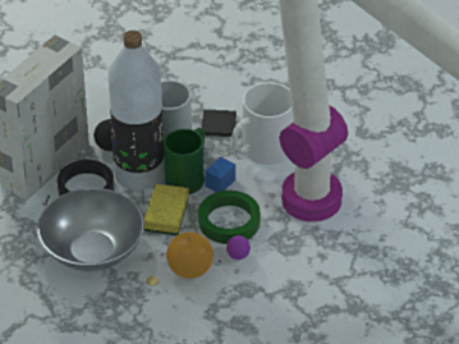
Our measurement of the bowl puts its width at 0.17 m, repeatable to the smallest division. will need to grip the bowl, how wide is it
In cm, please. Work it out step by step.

True size ≈ 17.0 cm (given)
Answer: 17.0 cm
